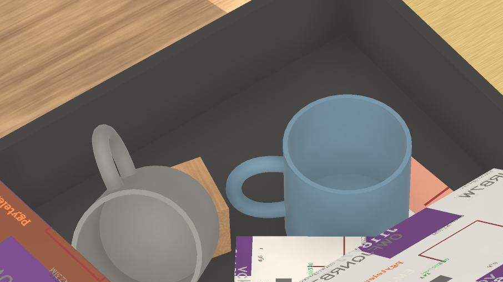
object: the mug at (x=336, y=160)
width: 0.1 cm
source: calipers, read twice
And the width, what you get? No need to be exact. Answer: Roughly 0.1 m. The 0.1 cm figure must have the wrong number or unit.
